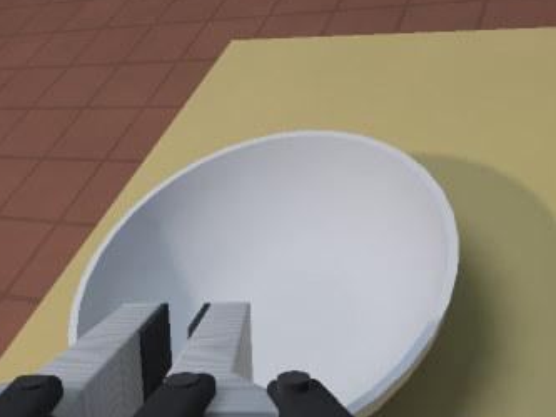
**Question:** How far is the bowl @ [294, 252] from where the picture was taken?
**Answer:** 0.257 meters

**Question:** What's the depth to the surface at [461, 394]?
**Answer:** 0.196 meters

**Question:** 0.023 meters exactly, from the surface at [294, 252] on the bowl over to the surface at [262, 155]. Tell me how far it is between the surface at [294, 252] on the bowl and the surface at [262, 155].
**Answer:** 0.023 meters

